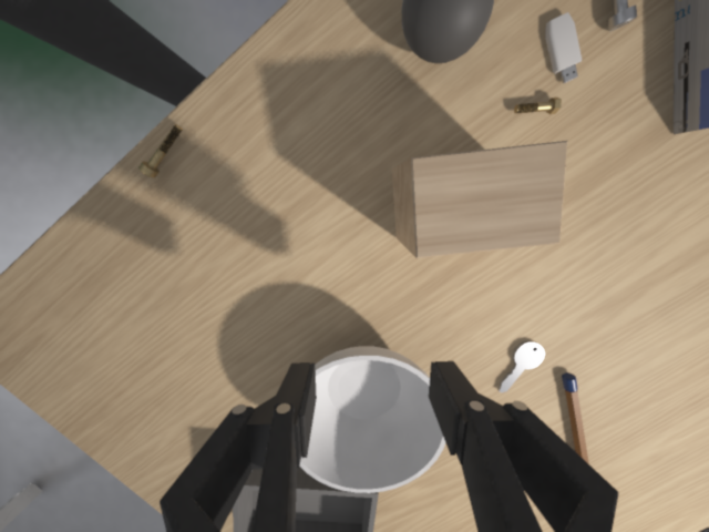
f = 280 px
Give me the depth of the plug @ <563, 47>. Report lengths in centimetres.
It's 15.5 cm away.
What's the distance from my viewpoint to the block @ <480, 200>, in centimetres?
Roughly 12 cm.
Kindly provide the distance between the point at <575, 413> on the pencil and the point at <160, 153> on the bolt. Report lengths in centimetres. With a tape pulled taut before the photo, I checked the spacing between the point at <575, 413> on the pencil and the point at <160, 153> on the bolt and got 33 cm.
Using the given value, 33 cm.
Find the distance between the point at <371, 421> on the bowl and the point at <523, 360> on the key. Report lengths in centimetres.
It comes to 11.9 cm.
